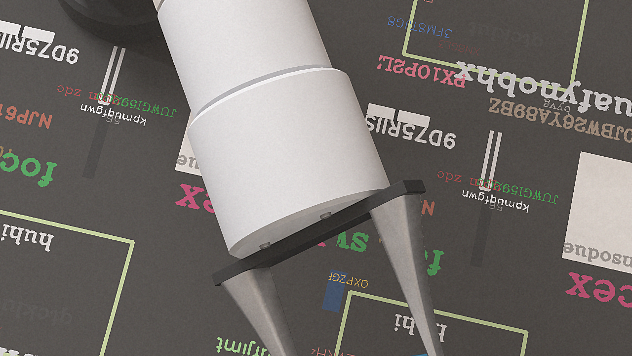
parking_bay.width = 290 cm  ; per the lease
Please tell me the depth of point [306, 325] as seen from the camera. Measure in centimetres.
About 96 cm.
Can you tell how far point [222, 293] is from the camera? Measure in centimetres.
About 96 cm from the camera.
